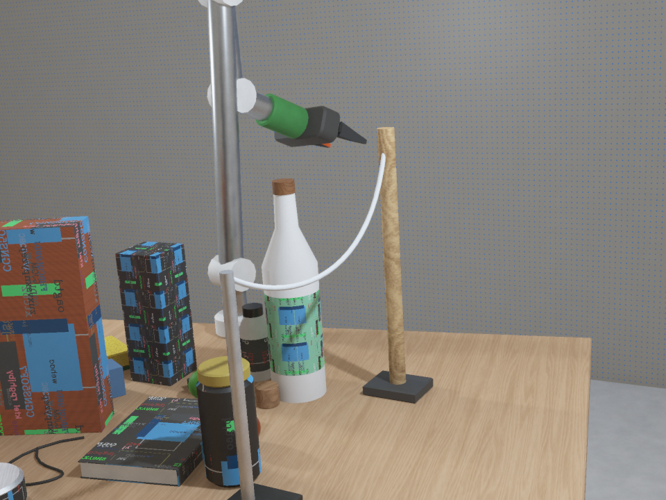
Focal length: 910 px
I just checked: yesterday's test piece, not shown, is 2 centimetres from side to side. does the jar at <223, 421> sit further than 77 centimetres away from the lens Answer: Yes
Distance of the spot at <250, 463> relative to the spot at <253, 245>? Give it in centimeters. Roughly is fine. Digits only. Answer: 306
